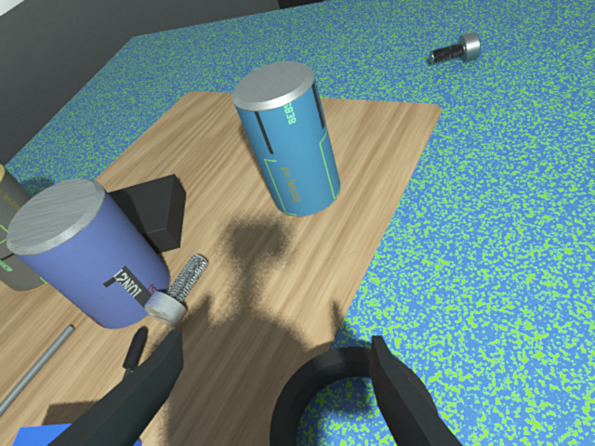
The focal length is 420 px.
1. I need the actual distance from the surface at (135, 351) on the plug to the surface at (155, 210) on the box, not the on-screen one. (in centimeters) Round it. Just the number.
14
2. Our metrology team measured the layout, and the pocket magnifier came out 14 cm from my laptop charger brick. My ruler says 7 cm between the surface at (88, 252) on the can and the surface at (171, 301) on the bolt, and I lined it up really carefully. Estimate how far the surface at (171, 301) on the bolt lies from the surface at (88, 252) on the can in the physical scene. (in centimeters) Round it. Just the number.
7
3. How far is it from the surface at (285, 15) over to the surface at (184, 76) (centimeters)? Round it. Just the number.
22
